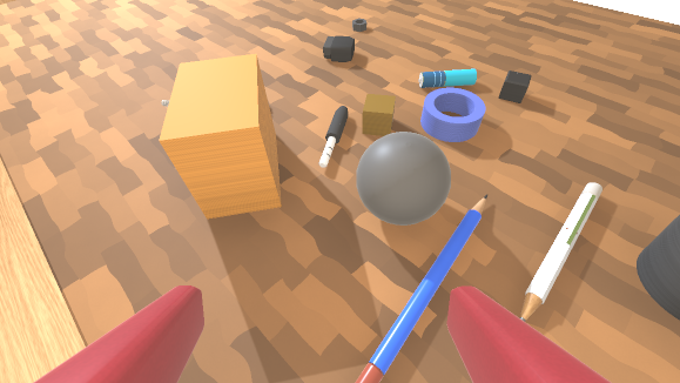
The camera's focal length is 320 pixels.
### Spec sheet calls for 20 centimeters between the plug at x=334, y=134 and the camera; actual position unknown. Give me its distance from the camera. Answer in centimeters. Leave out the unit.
25.4

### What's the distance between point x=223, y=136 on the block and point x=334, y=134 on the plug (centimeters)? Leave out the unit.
10.3

